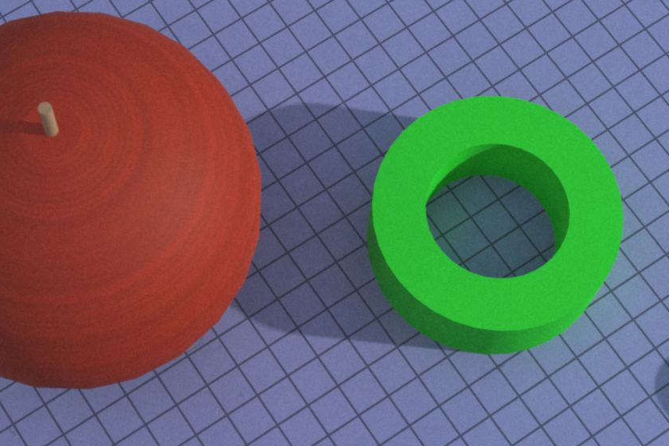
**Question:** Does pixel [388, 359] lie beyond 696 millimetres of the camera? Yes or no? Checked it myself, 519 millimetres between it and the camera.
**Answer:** No.

